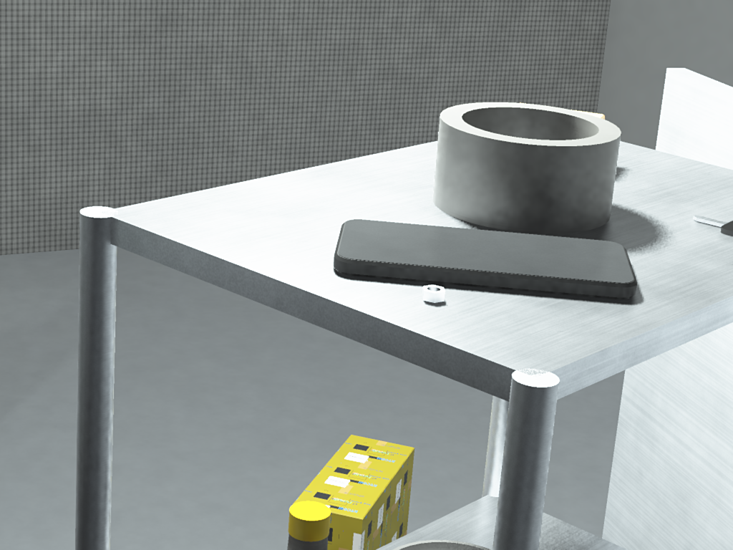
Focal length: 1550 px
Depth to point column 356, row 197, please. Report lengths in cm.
around 86.3cm
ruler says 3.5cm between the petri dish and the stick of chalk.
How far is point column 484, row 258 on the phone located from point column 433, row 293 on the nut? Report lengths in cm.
around 5.3cm
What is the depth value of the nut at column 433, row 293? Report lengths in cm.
around 70.5cm
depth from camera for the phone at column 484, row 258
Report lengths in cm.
around 74.8cm
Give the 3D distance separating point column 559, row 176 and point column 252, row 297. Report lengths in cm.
around 18.5cm
